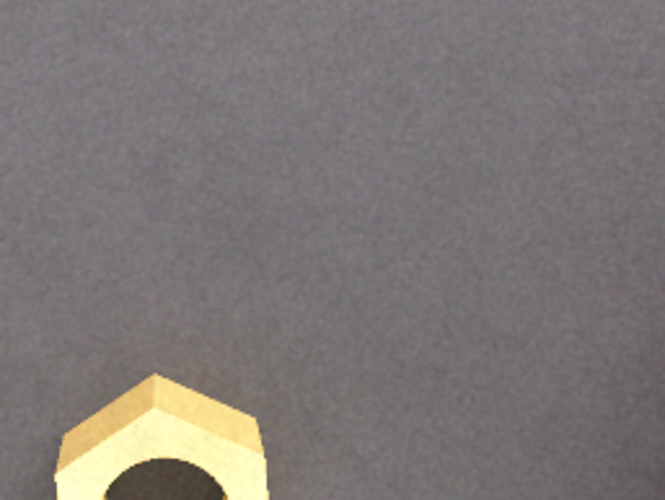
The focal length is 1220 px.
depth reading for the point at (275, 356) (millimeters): 201
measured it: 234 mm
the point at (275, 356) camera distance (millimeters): 234
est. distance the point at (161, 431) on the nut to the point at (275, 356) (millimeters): 30
